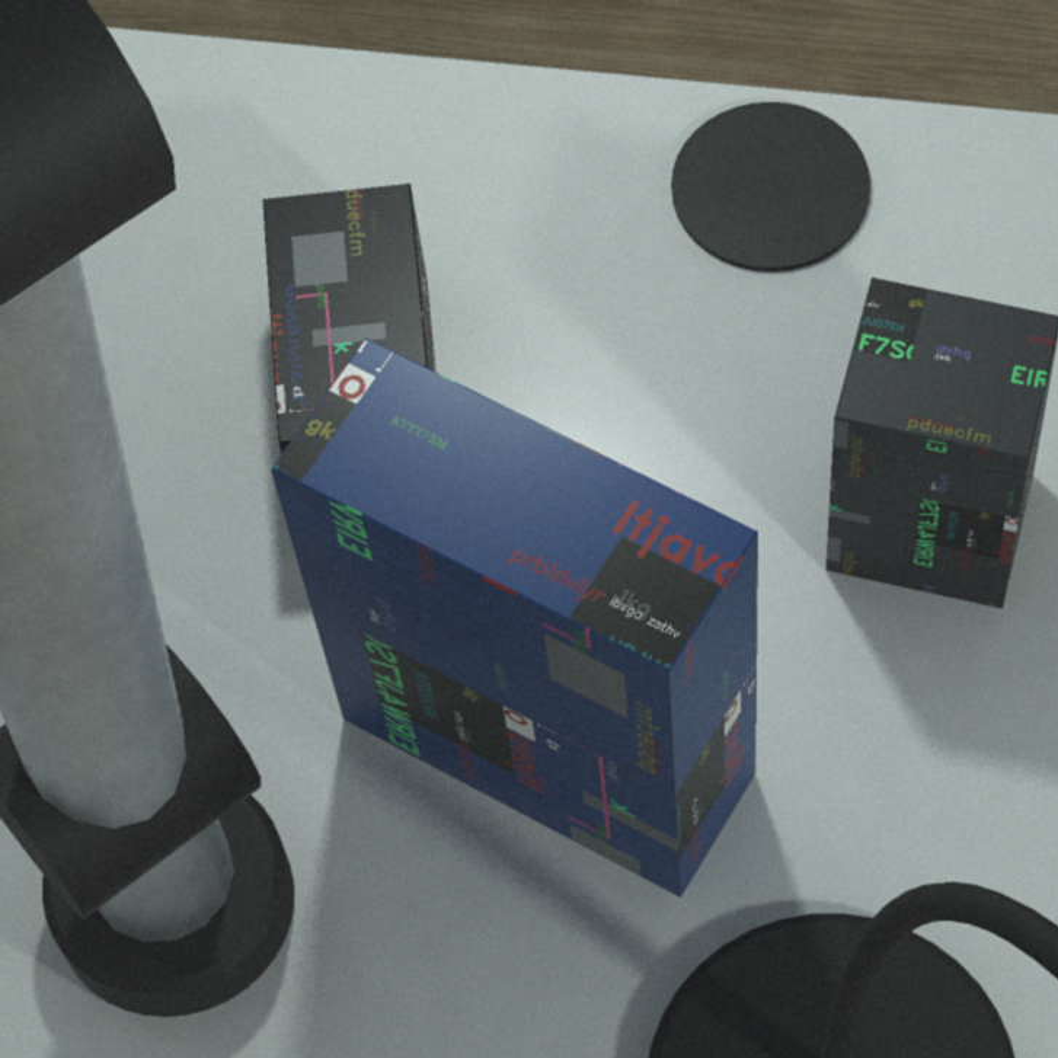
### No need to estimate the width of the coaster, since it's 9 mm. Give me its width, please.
It looks closer to 9 cm, so I'd double-check that 9 mm.

